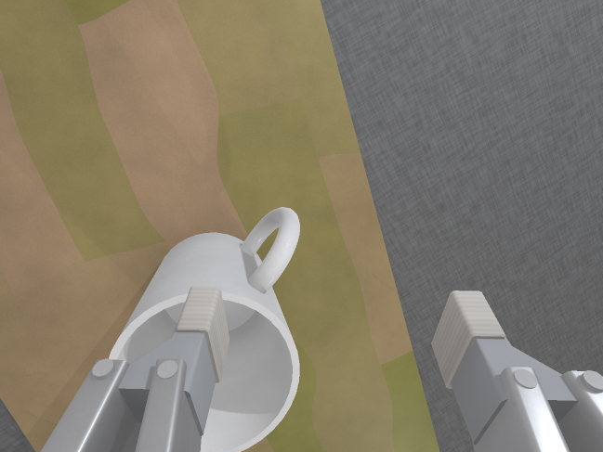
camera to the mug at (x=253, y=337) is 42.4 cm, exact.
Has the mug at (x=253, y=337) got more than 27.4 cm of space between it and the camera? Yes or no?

Yes.

